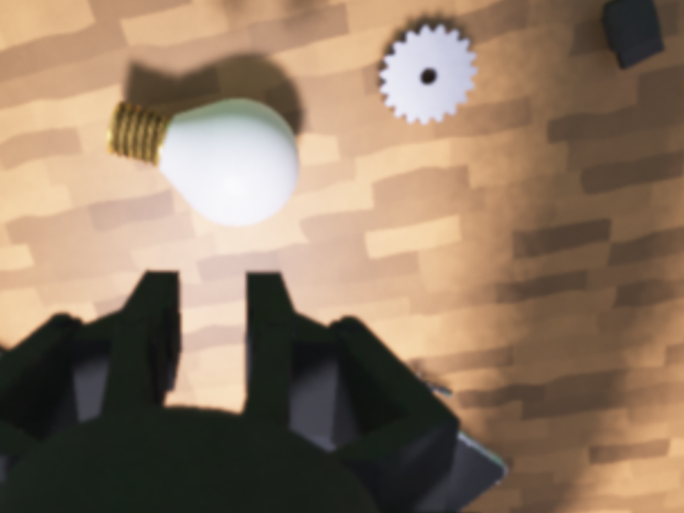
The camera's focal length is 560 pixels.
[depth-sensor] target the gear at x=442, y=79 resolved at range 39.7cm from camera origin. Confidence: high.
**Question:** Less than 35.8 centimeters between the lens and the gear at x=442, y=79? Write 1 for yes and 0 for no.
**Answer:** 0

